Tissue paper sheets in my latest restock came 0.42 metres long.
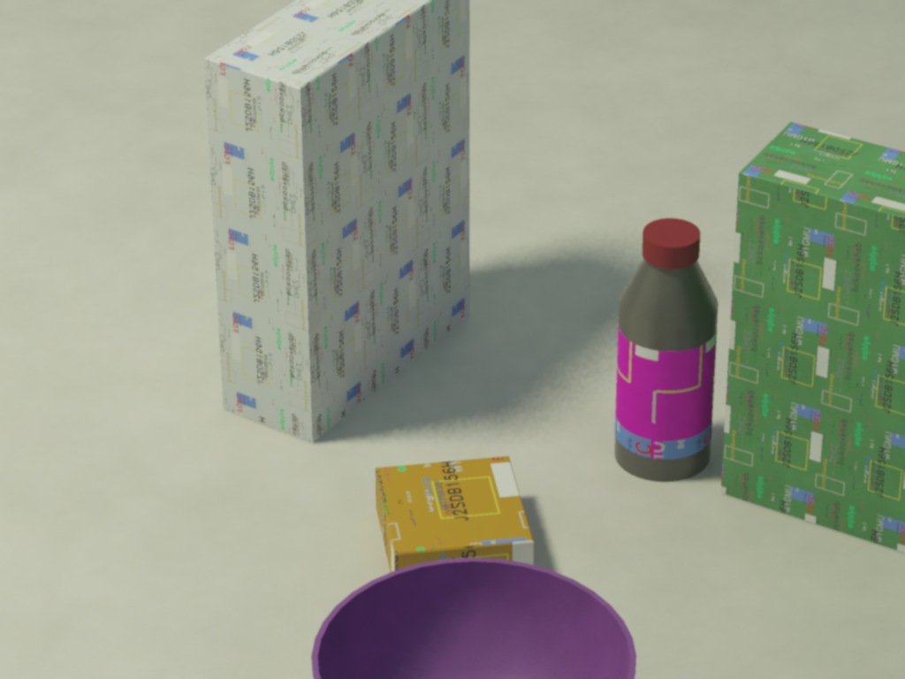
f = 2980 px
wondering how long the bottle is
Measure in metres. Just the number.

0.15

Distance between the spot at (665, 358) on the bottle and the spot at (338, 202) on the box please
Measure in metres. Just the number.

0.19

